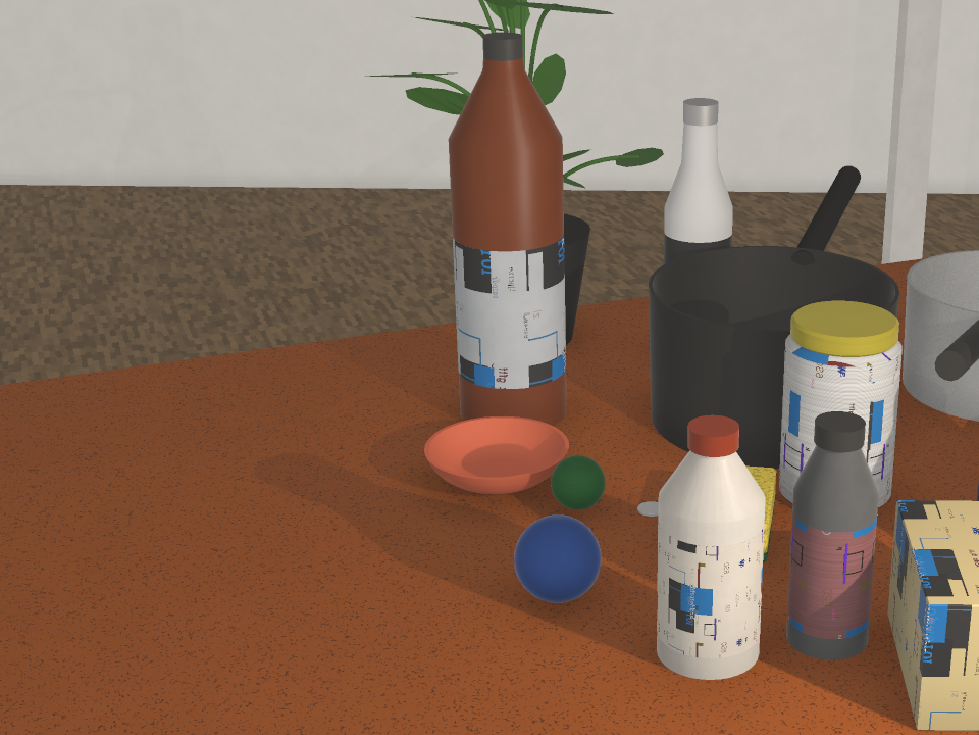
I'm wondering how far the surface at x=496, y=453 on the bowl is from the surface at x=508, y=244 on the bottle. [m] 0.162 metres
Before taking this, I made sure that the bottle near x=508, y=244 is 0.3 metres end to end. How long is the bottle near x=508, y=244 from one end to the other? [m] 0.3 metres
